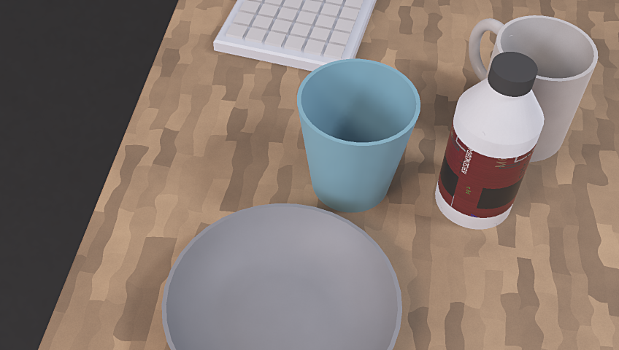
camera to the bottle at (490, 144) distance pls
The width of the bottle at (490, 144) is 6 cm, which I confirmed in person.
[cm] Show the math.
Physical size ~ 6.0 cm (from the question)
Endpoints: (452, 125), (531, 154)
Size in pixels = sqrt((531 - 452)**2 + (154 - 125)**2) = 84 px
Focal length ~ 740 px
Distance from the camera = focal length * physical size / size in pixels = 740 * 6.0 / 84 = 52.9 cm
